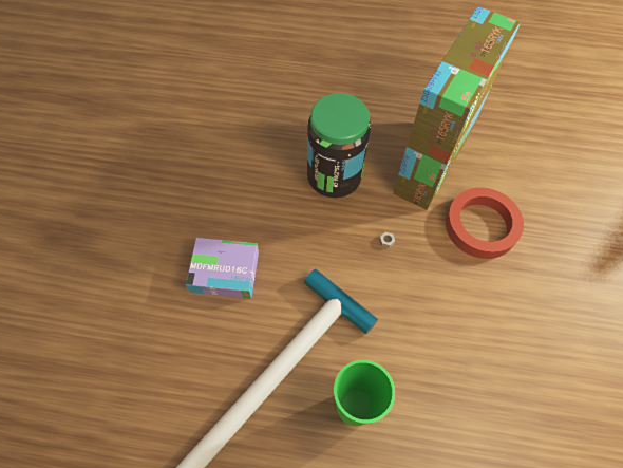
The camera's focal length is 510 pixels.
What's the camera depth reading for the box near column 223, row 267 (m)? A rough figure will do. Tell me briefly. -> Close to 0.7 meters.
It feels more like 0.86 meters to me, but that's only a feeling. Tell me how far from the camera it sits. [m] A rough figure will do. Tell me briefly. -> Close to 0.7 meters.
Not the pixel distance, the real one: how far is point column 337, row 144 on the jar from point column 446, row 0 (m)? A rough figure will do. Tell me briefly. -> Somewhere around 0.53 meters.
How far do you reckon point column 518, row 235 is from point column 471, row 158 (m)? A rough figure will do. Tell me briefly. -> Estimated: 0.16 meters.
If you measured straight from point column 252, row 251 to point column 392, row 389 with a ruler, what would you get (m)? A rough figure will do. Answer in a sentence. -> My estimate is 0.27 meters.
